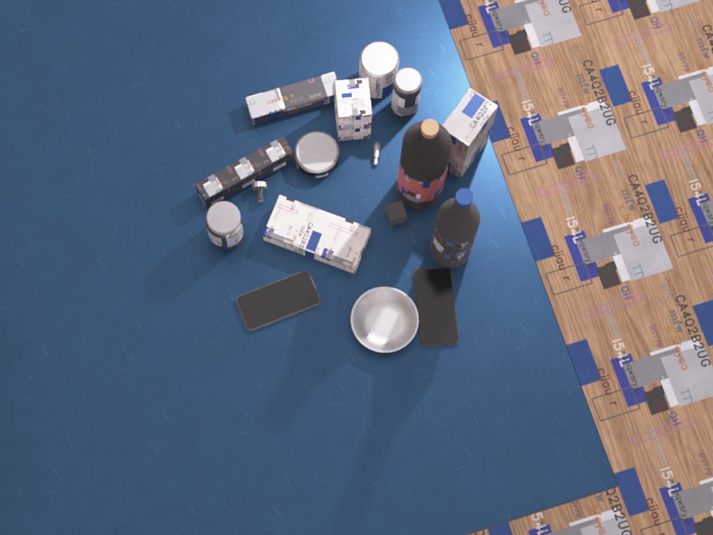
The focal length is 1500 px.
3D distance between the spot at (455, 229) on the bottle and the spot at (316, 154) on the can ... 36 centimetres
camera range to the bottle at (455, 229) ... 264 centimetres
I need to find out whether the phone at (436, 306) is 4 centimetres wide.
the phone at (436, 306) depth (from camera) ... 280 centimetres
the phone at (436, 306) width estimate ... 7 centimetres
